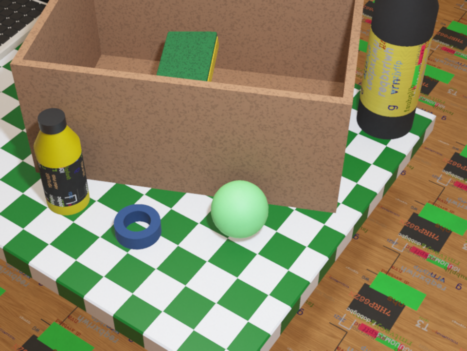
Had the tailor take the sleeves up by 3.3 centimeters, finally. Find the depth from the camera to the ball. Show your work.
Real size: about 6.5 cm
Opposite edges: (219, 229), (259, 189)
Apparent size = sqrt((259 - 219)^2 + (229 - 189)^2) = 57 px
Focal length: about 780 px
Distance from the camera = focal length * real size / apparent size = 780 * 6.5 / 57 = 88.9 cm
